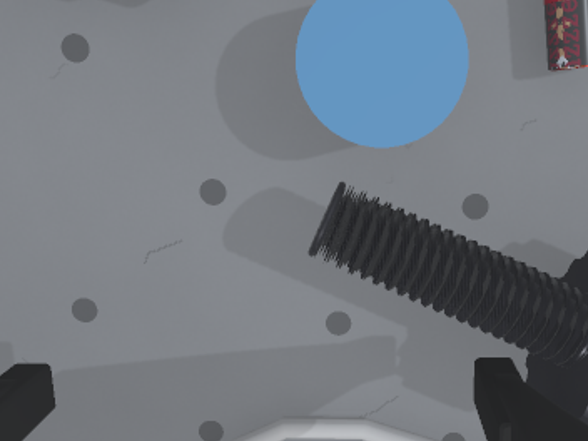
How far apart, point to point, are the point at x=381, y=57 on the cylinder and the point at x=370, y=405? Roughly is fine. approx. 8 cm
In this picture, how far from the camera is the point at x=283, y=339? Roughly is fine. approx. 14 cm
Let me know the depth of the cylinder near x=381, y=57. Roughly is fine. approx. 10 cm
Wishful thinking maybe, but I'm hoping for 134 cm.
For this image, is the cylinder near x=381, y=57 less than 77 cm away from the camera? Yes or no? yes
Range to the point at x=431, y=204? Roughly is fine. approx. 13 cm
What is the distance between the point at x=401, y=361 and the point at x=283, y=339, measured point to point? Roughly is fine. approx. 3 cm
